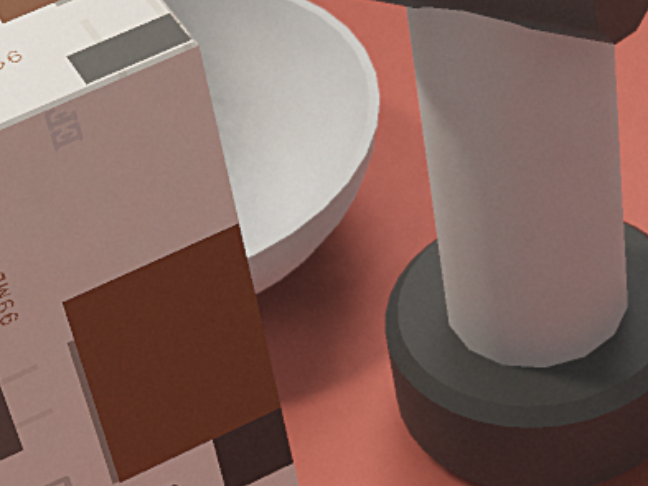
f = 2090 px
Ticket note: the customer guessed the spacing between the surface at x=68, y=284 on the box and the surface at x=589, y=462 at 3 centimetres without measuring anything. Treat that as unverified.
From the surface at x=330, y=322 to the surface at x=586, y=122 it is 15 centimetres.
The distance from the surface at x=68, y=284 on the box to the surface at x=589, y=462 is 19 centimetres.
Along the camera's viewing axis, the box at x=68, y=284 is 42 centimetres out.
